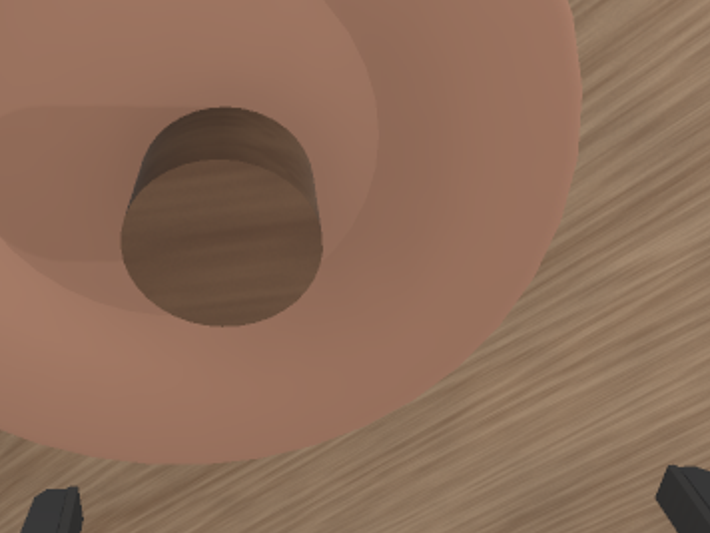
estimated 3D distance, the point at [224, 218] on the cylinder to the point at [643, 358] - 0.149 m.
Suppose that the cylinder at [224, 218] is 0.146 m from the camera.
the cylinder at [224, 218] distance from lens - 0.146 m.
